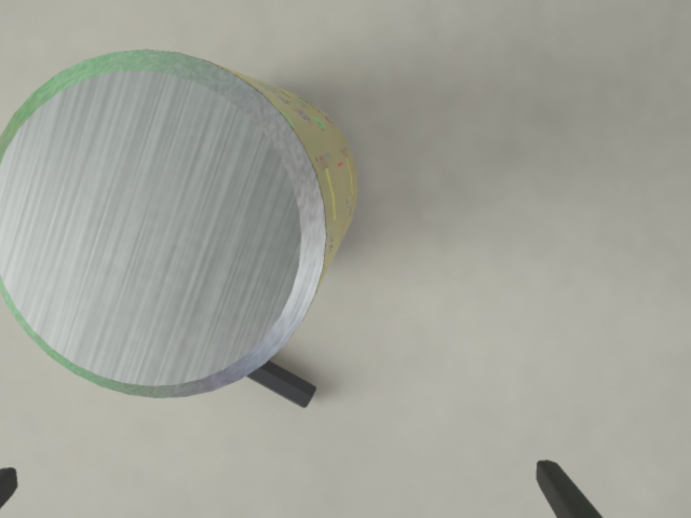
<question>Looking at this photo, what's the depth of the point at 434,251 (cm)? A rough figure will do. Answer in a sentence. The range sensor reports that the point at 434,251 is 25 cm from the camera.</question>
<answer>The stated value is 25 cm.</answer>
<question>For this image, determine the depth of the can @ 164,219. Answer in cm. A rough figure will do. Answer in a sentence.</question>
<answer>The depth is 13 cm.</answer>
